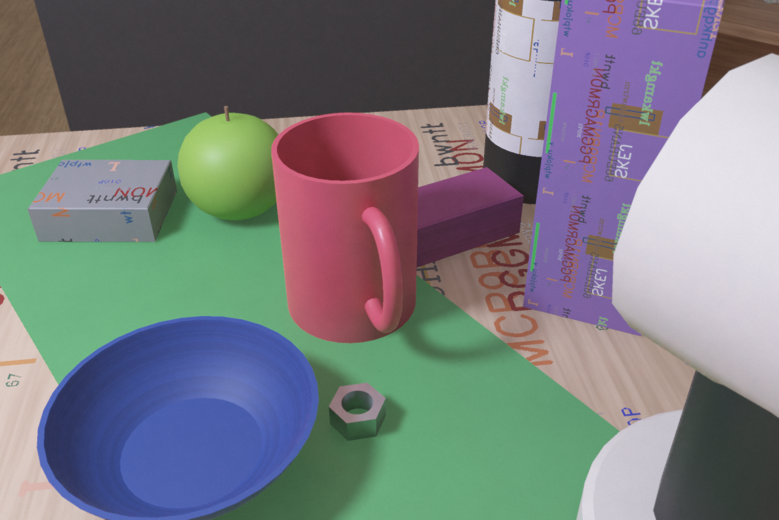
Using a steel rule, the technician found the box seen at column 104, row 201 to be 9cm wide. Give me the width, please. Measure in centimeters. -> 9cm
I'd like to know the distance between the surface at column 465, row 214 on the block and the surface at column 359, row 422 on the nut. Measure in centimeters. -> 17cm
